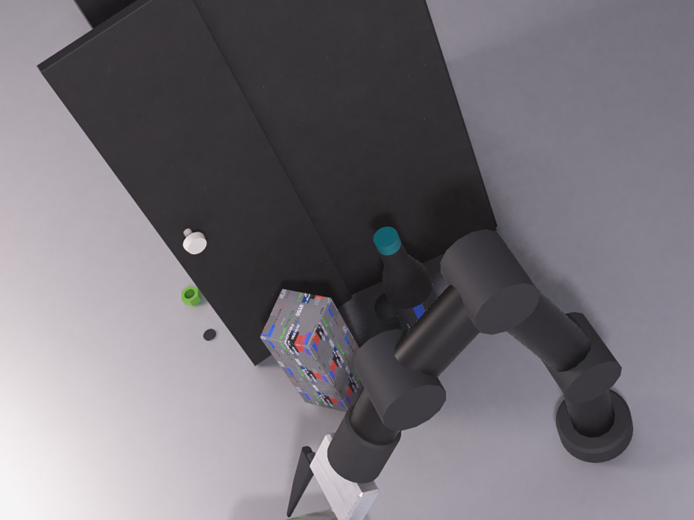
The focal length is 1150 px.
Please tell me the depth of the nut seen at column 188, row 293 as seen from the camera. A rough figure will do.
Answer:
170 cm
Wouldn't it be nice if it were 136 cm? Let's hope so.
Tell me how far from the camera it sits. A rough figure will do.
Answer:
170 cm
